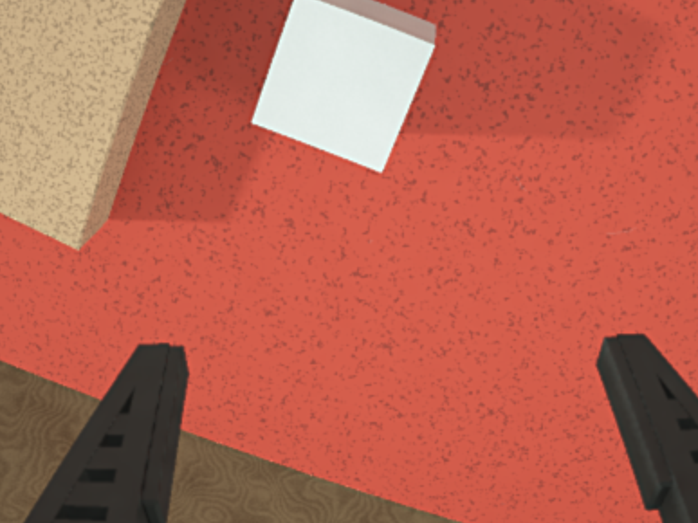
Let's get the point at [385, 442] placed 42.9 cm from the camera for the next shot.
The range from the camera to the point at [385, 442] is 30.9 cm.
